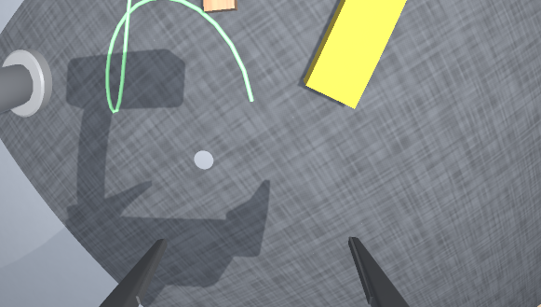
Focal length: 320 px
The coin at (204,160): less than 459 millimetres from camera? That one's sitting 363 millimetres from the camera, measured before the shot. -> Yep
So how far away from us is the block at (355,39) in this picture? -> Approximately 279 millimetres
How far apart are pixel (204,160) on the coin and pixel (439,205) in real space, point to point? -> Approximately 309 millimetres
